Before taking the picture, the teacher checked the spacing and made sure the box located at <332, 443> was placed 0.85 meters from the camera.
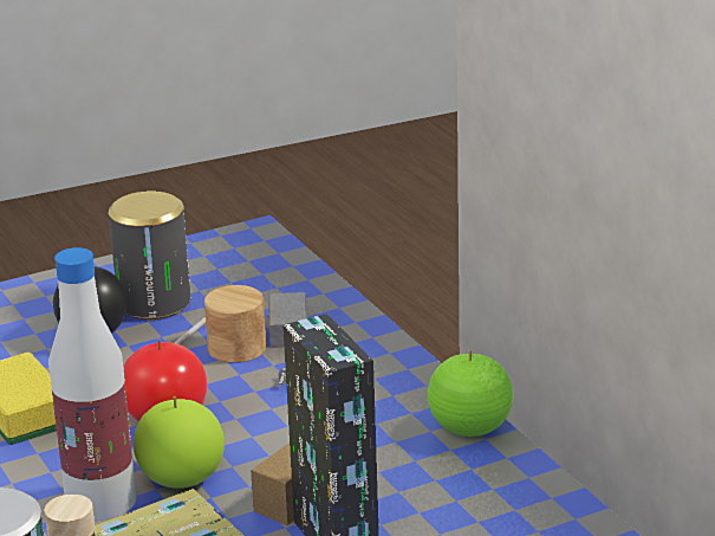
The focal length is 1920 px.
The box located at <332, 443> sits 0.85 meters from the camera.
